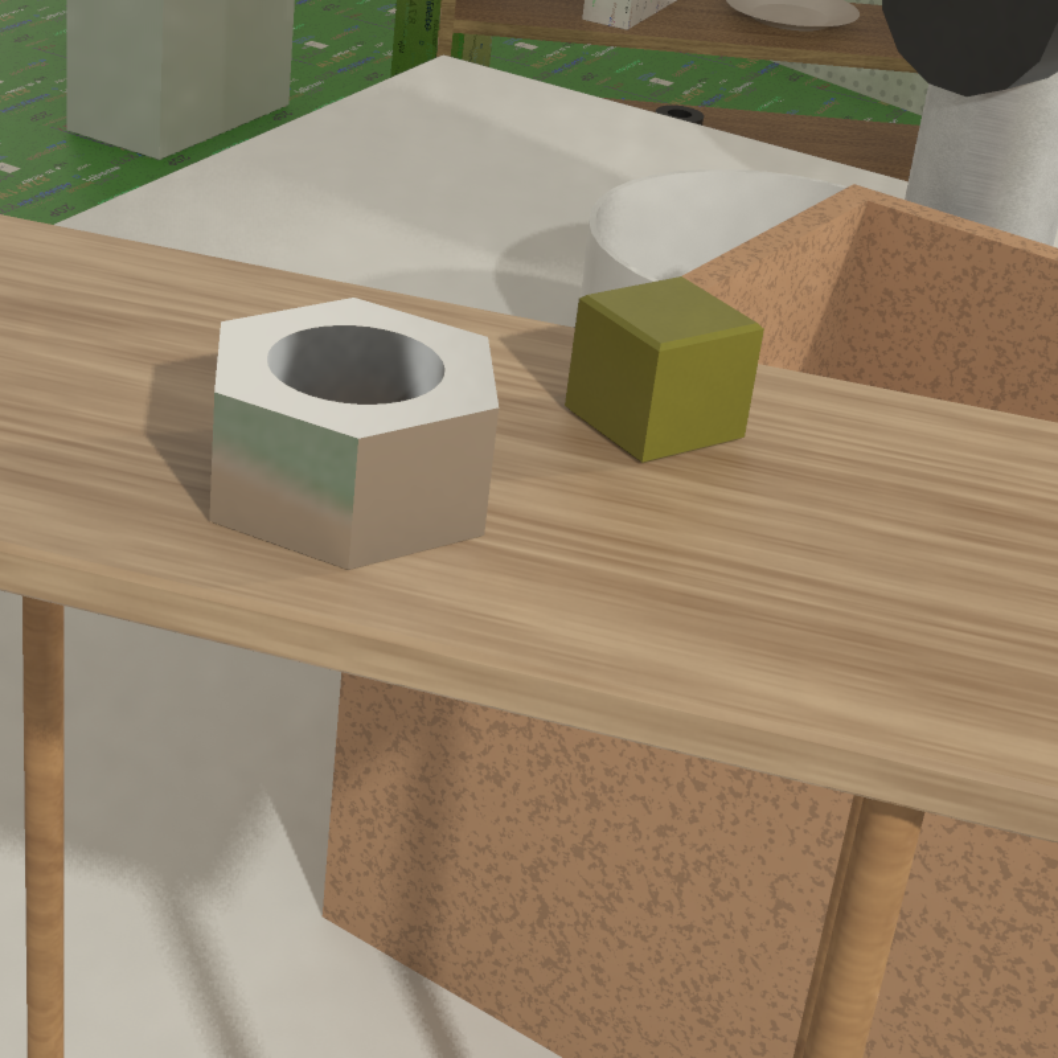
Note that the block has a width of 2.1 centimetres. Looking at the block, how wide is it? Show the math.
Physical size ≈ 2.1 cm, as given
So the width is 2.1 cm.
